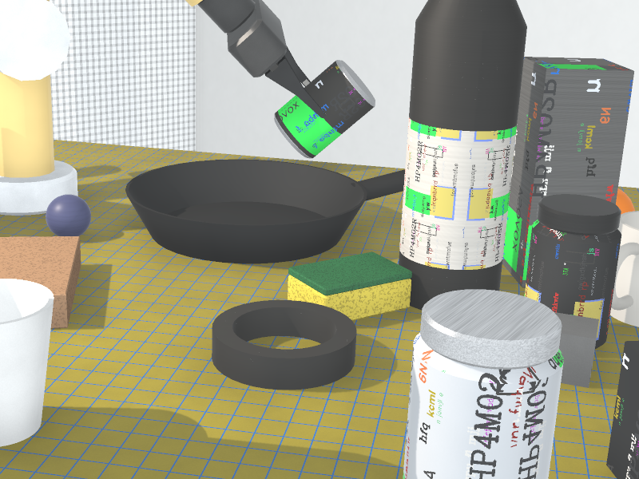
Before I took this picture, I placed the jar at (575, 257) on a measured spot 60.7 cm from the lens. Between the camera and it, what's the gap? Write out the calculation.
Distance from the camera = 60.7 cm (your figure)
So the depth is 60.7 cm.
